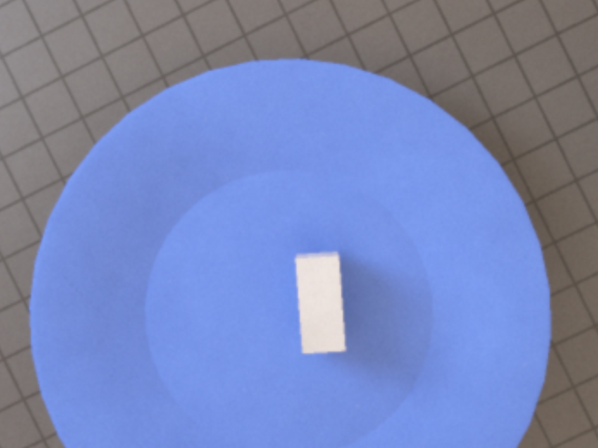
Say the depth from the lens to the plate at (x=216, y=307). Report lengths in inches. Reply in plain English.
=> The z-distance from the camera to the plate at (x=216, y=307) is 17 inches.
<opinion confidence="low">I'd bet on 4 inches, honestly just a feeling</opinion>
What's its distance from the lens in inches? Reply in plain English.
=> Relative to the camera, the plate at (x=216, y=307) sits at a depth of 17 inches.
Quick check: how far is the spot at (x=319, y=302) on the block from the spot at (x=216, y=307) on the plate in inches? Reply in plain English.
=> A string stretched from the spot at (x=319, y=302) on the block to the spot at (x=216, y=307) on the plate would measure 2 inches.
